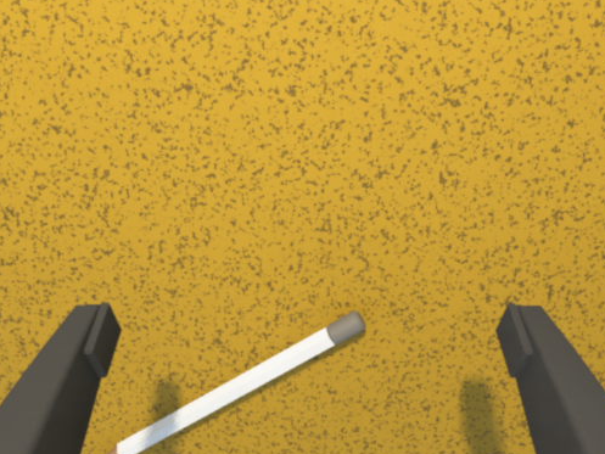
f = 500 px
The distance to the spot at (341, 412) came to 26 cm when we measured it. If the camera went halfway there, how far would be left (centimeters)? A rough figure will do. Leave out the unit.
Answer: 13
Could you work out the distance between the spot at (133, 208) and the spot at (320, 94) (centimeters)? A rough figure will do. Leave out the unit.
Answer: 10
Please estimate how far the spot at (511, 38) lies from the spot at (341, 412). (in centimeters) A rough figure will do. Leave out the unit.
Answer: 19
